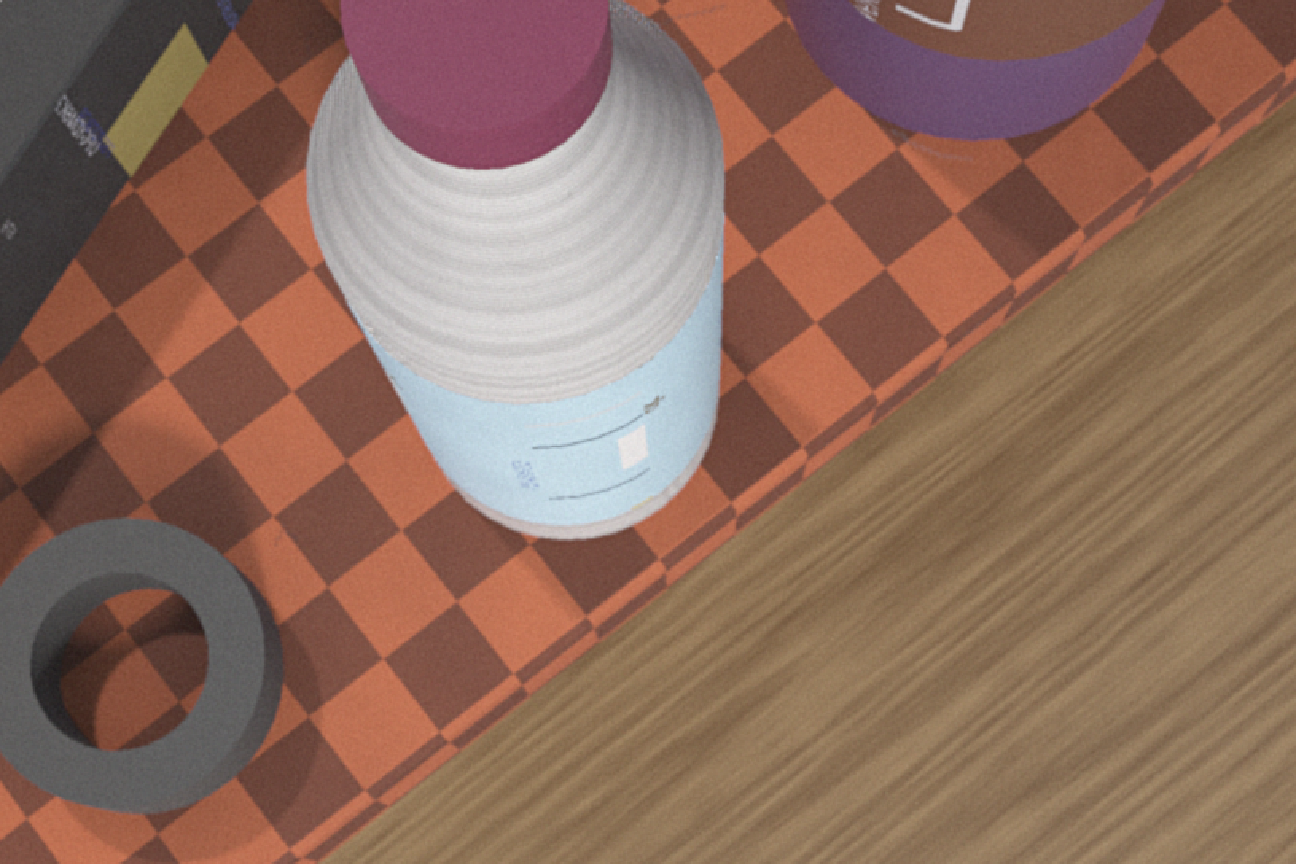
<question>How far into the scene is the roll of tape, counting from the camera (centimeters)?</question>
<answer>40.2 centimeters</answer>
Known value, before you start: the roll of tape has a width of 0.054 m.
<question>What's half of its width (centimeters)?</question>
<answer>2.7 centimeters</answer>
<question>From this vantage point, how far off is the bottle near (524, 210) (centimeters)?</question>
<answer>27 centimeters</answer>
